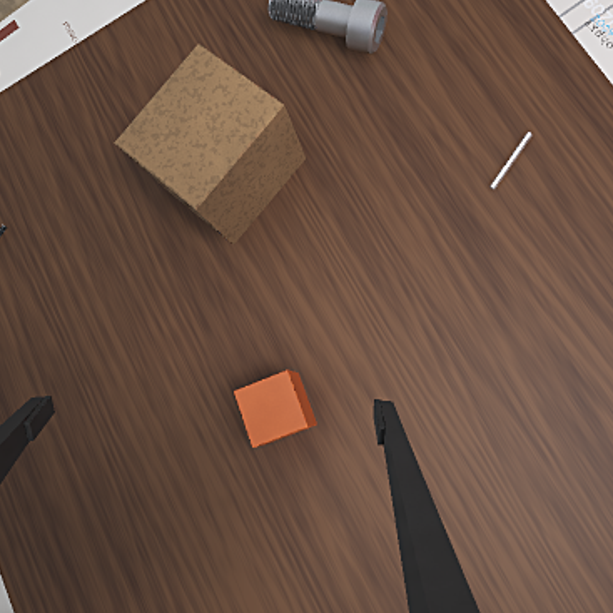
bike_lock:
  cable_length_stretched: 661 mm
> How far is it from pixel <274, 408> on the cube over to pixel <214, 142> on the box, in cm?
About 12.2cm
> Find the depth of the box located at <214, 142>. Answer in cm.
About 24.3cm
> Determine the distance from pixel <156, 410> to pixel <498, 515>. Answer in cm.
About 17.4cm
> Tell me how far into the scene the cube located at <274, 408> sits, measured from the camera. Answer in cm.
About 24.6cm
